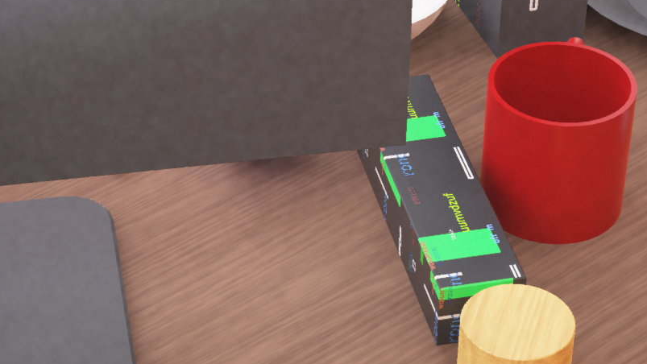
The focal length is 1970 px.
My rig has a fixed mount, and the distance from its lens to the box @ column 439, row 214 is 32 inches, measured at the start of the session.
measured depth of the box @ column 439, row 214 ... 32 inches
